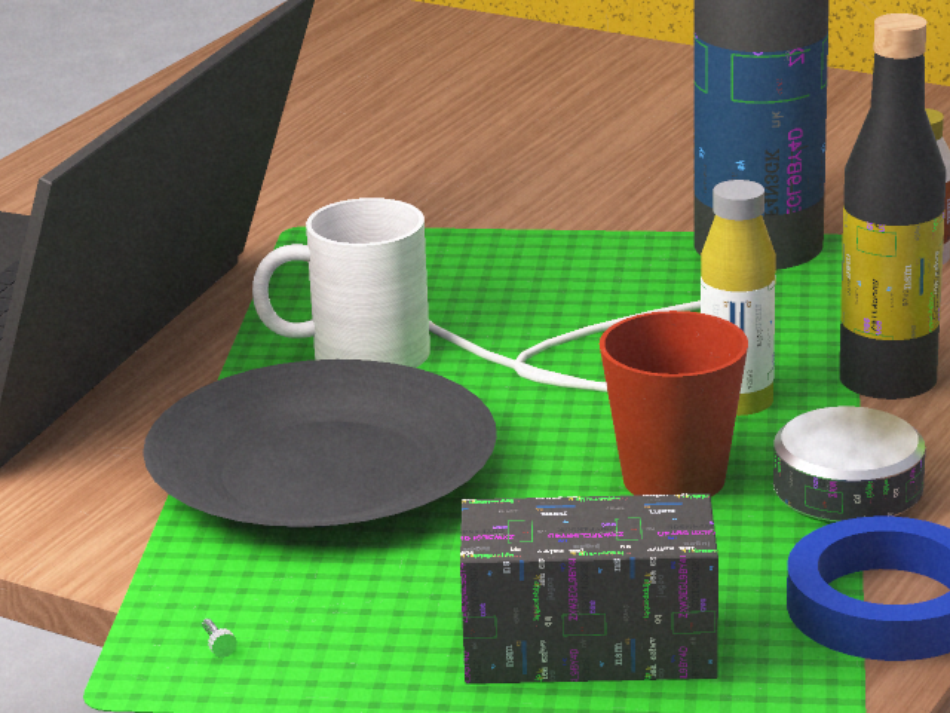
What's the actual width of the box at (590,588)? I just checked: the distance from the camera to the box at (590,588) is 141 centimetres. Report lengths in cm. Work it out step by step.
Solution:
Distance ≈ 141.0 cm (given)
Edges: (462, 592), (717, 585)
Apparent size = √((717 − 462)² + (592 − 585)²) = 255 px
Focal length ≈ 2810 px
Physical size = distance × apparent size / focal length = 141.0 × 255 / 2810 = 12.8 cm
